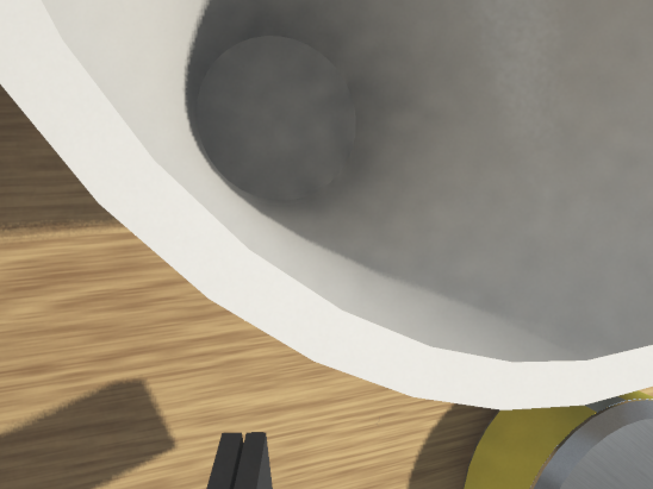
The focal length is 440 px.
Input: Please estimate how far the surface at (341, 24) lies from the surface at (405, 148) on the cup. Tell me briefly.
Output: ~3.6 centimeters
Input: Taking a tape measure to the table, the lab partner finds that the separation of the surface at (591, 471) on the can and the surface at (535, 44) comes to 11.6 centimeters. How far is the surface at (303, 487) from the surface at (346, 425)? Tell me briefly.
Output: Straight line: 2.2 centimeters.
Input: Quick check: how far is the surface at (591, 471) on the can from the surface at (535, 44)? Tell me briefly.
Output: 11.6 centimeters
